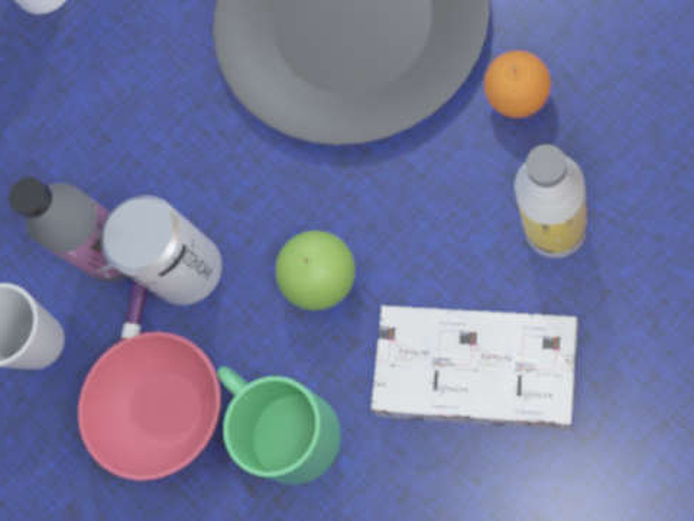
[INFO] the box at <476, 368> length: 164 mm
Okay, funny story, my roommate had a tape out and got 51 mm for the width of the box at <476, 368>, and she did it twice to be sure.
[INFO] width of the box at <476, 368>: 51 mm
